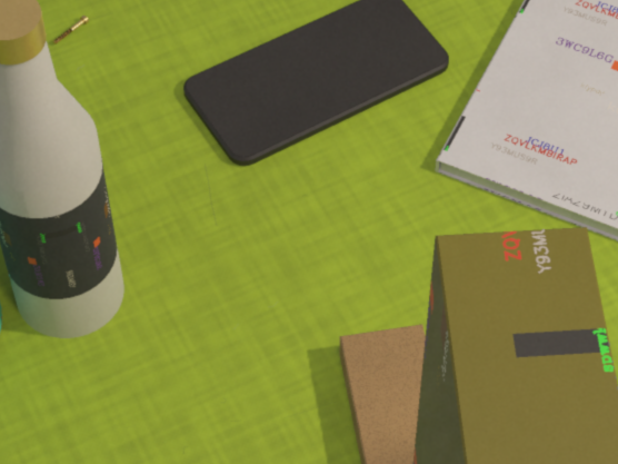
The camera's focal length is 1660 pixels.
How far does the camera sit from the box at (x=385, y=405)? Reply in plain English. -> Close to 87.2 centimeters.
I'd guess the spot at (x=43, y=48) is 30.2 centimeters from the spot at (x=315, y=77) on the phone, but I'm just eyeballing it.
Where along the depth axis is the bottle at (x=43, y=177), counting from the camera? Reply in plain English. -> About 80.3 centimeters.
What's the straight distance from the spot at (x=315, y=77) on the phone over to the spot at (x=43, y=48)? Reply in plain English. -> It comes to 28.3 centimeters.
